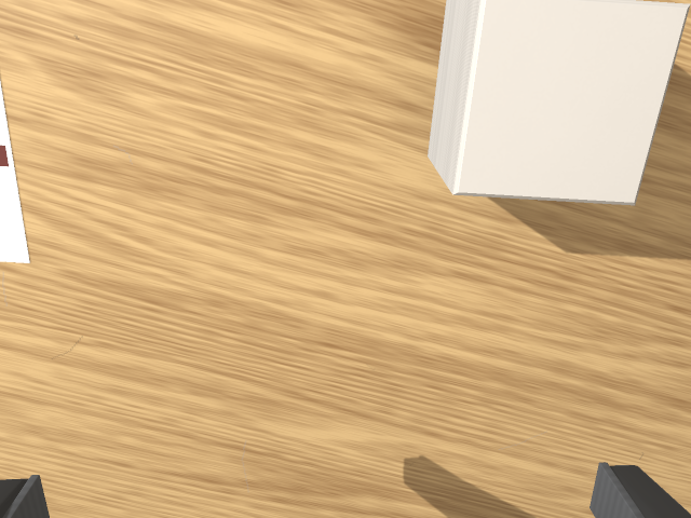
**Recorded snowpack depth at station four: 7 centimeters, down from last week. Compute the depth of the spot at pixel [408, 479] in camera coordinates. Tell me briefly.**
21 centimeters from the camera.

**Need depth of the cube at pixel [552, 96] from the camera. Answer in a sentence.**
I'd estimate 12 centimeters.

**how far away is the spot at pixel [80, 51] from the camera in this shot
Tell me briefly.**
Maybe 15 centimeters.

